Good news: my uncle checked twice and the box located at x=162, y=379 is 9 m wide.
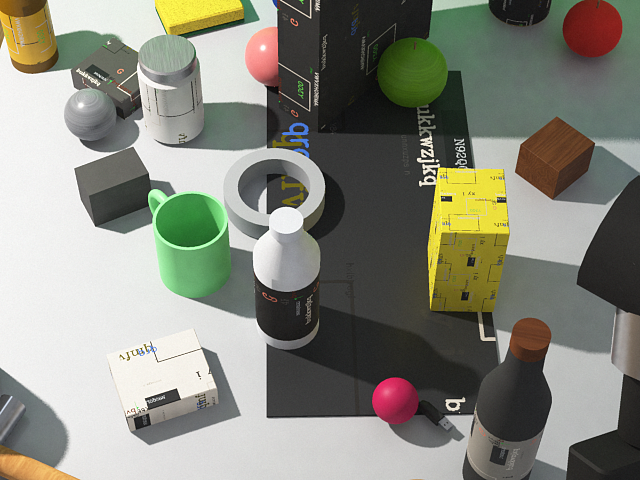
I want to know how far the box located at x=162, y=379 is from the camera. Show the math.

9 m can't be right, so I'll go by the picture.
Actual span ≈ 8.7 cm
Edge pixels: (117, 393), (207, 364)
Apparent span = √((207 - 117)² + (393 - 364)²) = 95 px
Focal length ≈ 1280 px
Depth = focal length × actual span / apparent span = 1280 × 8.7 / 95 = 117.2 cm
